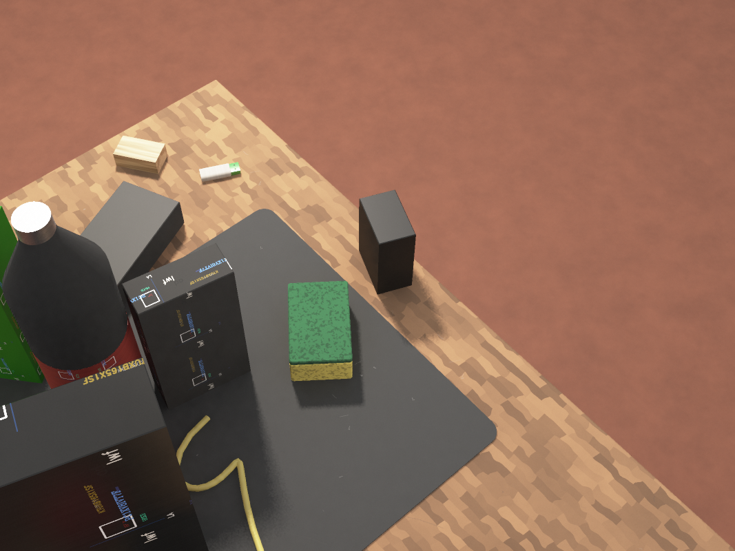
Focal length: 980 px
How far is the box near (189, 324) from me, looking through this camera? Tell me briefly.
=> The box near (189, 324) is at a depth of 0.902 m.
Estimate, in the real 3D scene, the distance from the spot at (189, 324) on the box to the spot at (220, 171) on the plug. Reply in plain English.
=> Straight-line distance, the spot at (189, 324) on the box to the spot at (220, 171) on the plug: 0.319 m.
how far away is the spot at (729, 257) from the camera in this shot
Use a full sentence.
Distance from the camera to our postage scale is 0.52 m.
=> The camera sees the spot at (729, 257) at a depth of 1.929 m.
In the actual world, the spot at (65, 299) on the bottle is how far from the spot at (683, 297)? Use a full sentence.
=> The segment joining the spot at (65, 299) on the bottle and the spot at (683, 297) has a length of 1.381 m.
